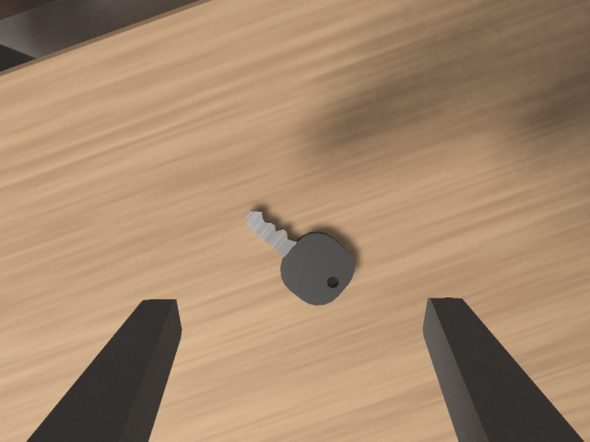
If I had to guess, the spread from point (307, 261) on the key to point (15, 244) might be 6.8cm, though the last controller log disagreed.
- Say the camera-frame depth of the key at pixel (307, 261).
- Roughly 14.7cm from the viewpoint.
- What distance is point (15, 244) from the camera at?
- Point (15, 244) sits about 14.7cm away.
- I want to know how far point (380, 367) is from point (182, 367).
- Estimated: 6.9cm.
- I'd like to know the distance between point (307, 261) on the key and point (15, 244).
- About 9.7cm, straight-line.
